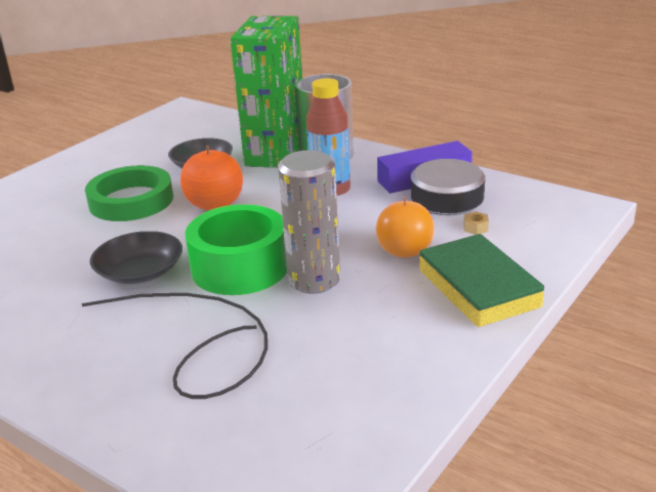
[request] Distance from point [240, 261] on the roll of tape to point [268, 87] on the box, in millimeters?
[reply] A straight line from point [268, 87] on the box to point [240, 261] on the roll of tape would be 298 millimetres long.
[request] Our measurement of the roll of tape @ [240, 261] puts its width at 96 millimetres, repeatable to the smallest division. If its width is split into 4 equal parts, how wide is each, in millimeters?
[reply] That would be 24 millimetres.
